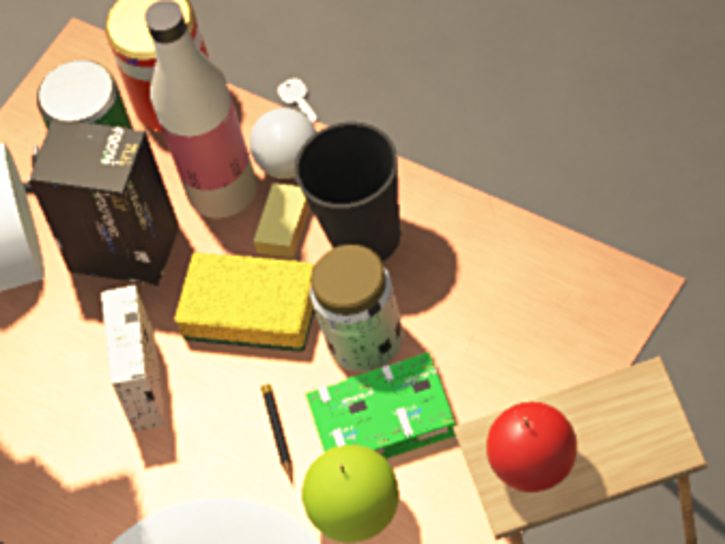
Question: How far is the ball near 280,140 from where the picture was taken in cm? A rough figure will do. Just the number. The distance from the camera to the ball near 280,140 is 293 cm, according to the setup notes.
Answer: 293

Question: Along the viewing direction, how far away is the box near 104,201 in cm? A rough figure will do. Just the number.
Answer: 282

